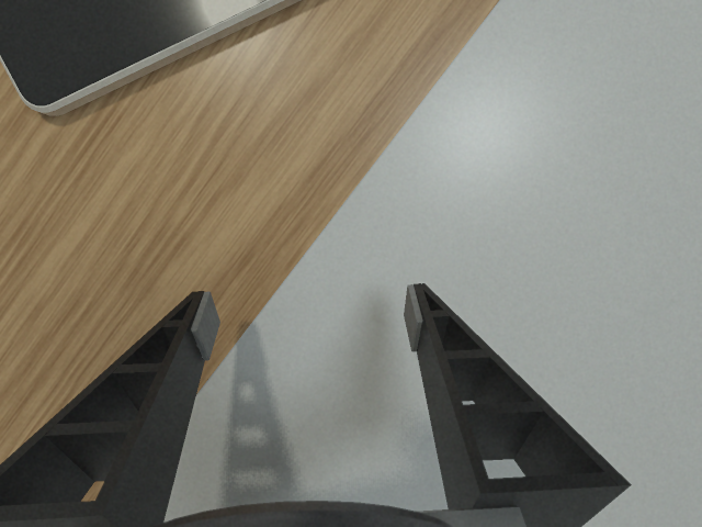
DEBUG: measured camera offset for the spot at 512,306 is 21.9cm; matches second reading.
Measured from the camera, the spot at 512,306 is 21.9cm away.
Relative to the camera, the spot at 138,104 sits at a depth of 20cm.
